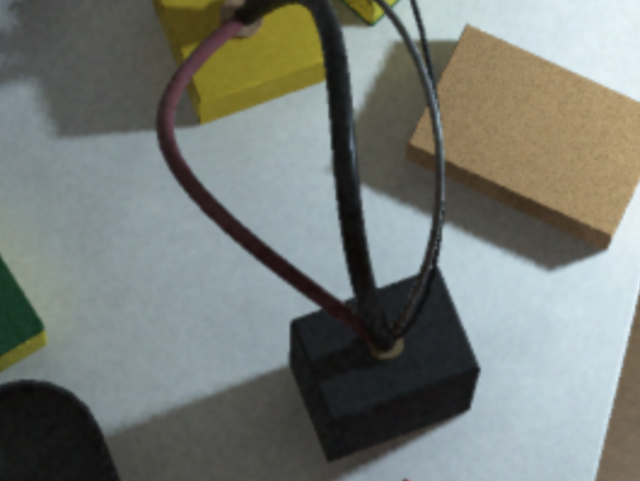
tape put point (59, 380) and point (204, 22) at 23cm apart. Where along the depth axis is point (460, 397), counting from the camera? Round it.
approx. 192cm
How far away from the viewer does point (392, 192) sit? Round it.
approx. 201cm
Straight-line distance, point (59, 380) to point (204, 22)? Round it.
23cm
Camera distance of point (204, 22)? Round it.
approx. 199cm
